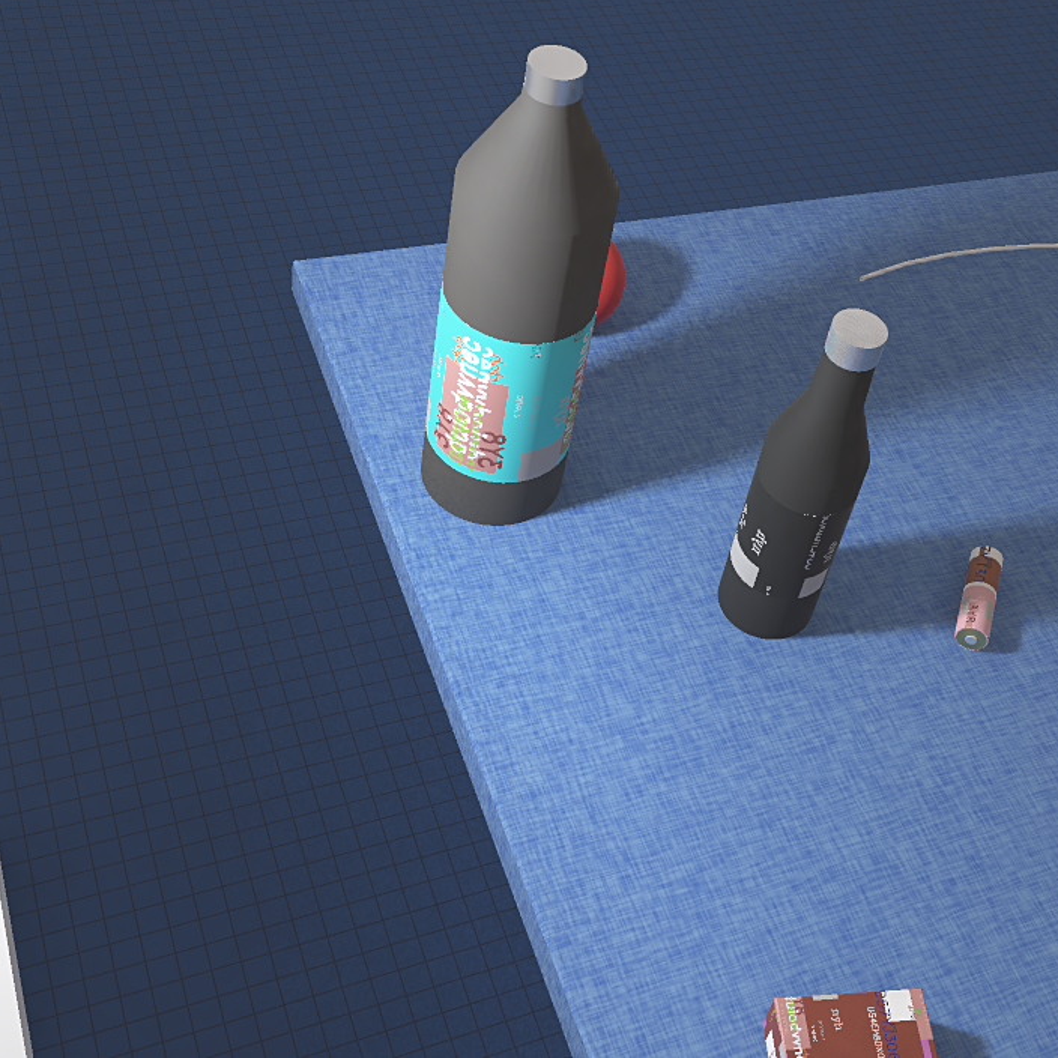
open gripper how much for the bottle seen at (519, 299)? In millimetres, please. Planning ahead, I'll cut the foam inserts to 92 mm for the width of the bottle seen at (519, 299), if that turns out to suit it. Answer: Approx. 84 mm
